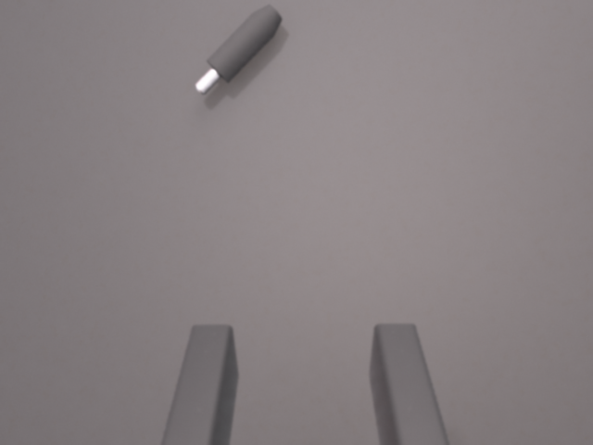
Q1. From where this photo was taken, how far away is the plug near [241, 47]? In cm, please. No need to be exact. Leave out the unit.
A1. 18

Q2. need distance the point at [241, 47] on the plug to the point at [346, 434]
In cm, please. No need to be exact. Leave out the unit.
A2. 15

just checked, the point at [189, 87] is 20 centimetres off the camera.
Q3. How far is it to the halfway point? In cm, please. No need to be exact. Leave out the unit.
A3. 10

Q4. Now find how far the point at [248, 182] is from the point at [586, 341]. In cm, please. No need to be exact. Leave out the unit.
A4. 13

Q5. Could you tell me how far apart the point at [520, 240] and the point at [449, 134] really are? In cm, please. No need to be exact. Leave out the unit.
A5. 5

